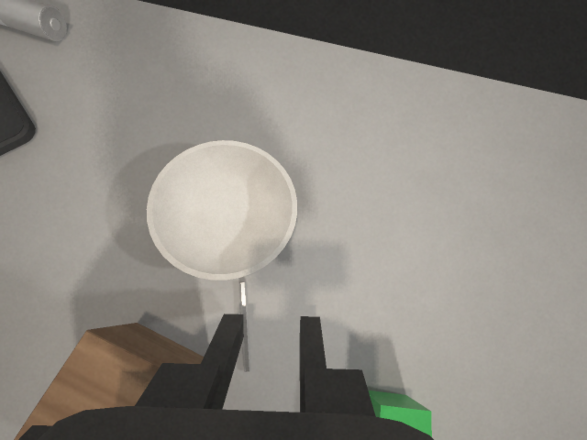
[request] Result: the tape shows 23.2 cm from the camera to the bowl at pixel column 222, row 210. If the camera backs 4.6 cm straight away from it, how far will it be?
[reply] Going by the figure you gave, it's 27.8 cm.
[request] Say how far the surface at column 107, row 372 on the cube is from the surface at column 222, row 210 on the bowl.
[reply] I get 12.9 cm.
